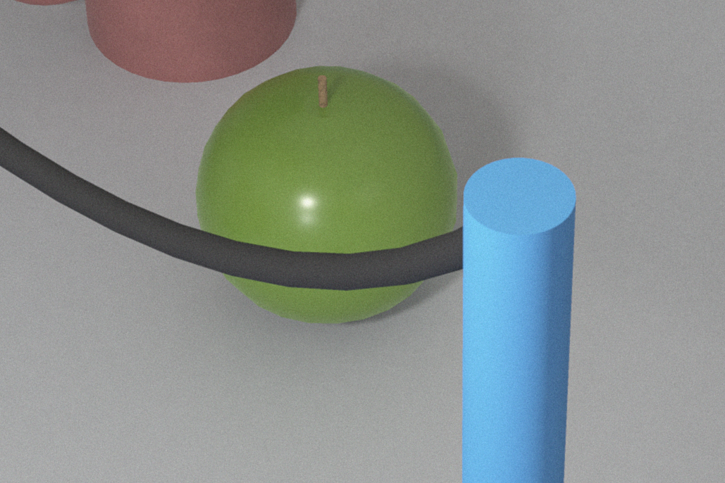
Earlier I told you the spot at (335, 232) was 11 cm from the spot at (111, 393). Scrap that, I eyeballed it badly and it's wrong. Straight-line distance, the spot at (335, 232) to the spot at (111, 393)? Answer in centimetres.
8.6 cm
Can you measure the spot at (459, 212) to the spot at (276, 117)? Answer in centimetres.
9.3 cm
